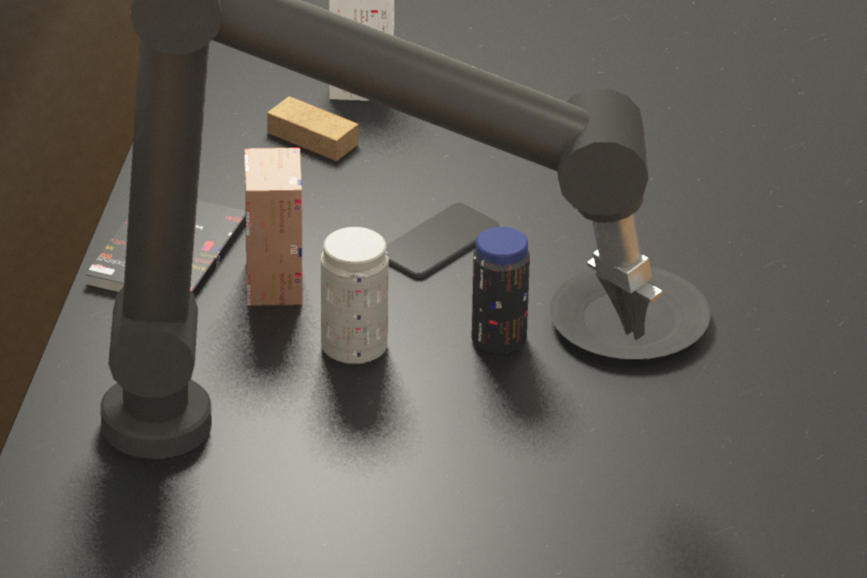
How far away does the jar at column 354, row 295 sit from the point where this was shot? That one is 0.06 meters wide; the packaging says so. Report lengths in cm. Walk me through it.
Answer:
True span ≈ 6.0 cm (your figure)
Opposite edges: (321, 295), (387, 295)
Apparent span = 387 - 321 = 66 px
Focal length ≈ 4090 px
Depth = focal length * true span / apparent span = 4090 * 6.0 / 66 = 371.8 cm
